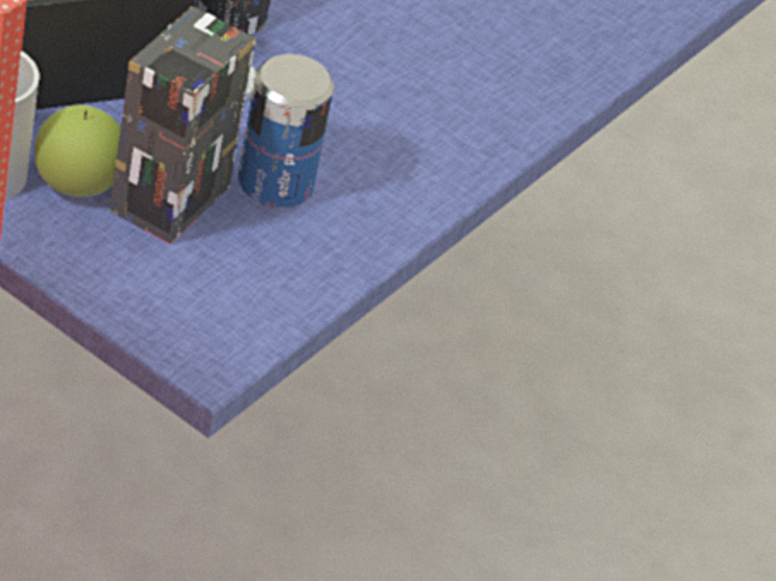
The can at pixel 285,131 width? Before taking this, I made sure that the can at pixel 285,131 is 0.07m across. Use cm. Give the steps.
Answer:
Real span = 7.0 cm (from the question)
So the width is 7.0 cm.
